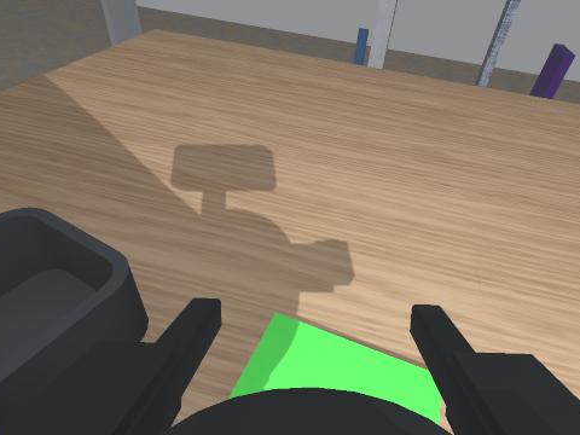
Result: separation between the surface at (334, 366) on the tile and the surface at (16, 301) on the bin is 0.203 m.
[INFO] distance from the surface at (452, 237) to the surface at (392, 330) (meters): 0.121
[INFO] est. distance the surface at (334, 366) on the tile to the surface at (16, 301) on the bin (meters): 0.203
